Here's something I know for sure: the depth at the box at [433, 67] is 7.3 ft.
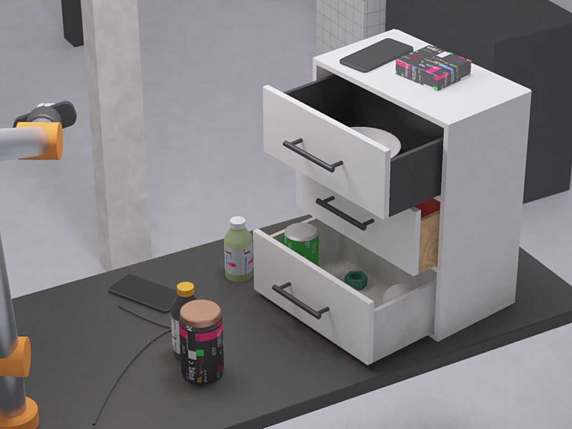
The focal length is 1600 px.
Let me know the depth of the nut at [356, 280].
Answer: 7.9 ft.
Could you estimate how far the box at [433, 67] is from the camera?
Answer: 7.3 ft.
